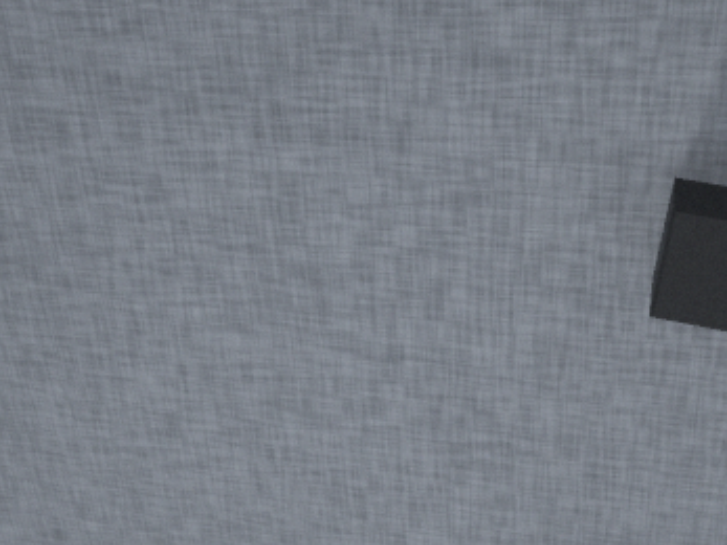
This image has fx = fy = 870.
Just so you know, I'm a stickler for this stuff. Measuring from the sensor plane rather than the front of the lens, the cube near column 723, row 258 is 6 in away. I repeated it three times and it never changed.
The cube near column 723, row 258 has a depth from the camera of 6 in.
